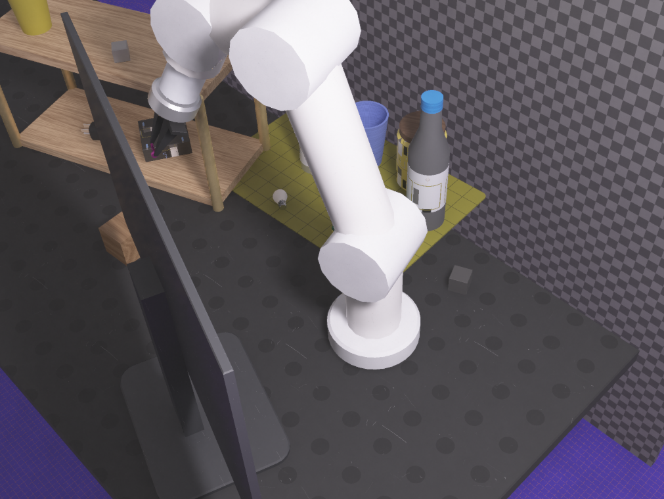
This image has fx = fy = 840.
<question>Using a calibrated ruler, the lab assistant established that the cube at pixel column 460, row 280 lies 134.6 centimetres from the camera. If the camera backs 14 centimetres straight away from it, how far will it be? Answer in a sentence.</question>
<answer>That comes to 148.6 centimetres.</answer>
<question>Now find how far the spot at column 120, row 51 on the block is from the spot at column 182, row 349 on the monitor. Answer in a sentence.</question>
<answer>Measured in 3D, the distance from the spot at column 182, row 349 on the monitor to the spot at column 120, row 51 on the block is 59 centimetres.</answer>
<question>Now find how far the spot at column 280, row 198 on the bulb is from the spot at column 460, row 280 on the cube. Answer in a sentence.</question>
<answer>Measured point to point, the spot at column 460, row 280 on the cube and the spot at column 280, row 198 on the bulb are 36.5 centimetres apart.</answer>
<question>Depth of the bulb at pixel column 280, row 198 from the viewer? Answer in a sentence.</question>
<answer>The distance from the camera to the bulb at pixel column 280, row 198 is 150.3 centimetres.</answer>
